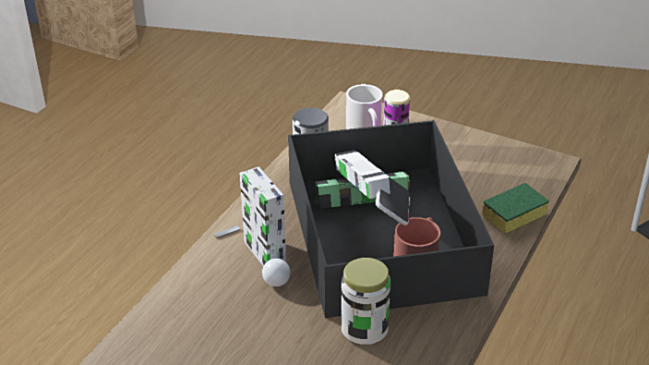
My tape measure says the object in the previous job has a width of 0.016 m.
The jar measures 0.08 m across.
